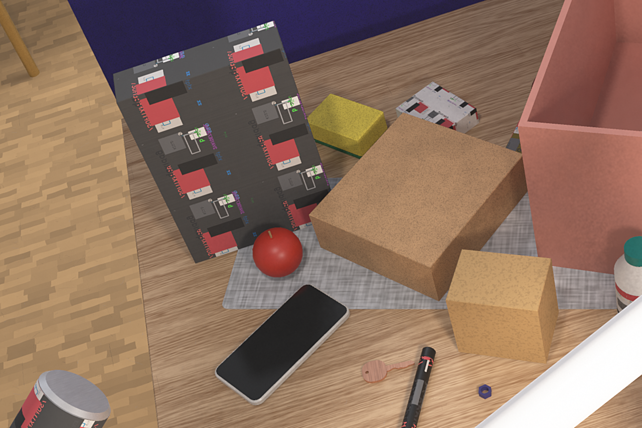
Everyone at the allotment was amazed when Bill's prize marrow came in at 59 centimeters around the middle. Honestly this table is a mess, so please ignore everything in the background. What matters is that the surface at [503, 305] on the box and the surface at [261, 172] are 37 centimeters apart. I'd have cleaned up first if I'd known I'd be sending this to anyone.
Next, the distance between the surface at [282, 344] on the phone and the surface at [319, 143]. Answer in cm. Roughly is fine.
35
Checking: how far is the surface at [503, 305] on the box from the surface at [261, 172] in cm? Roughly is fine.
37
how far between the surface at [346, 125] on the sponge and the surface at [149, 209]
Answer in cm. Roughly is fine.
30
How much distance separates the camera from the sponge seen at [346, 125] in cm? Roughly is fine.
155
